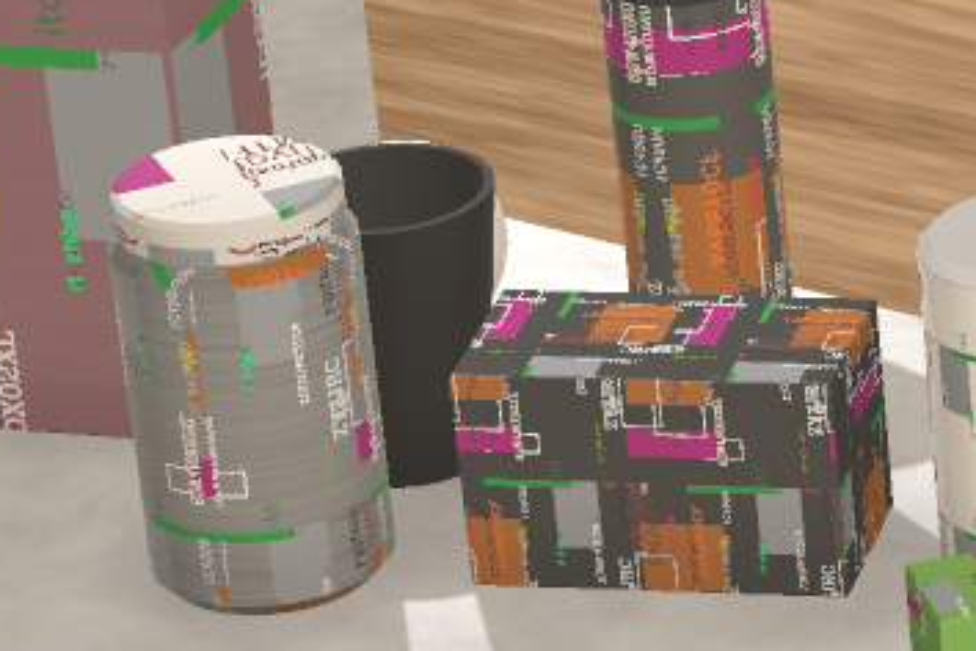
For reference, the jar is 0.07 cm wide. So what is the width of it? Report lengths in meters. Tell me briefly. That 0.07 cm doesn't fit this picture. I'd estimate 0.07 meters.
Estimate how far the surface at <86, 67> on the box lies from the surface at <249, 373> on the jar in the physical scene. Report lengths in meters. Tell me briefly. Around 0.16 meters, point to point.
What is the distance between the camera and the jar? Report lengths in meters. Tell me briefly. About 2.25 meters.
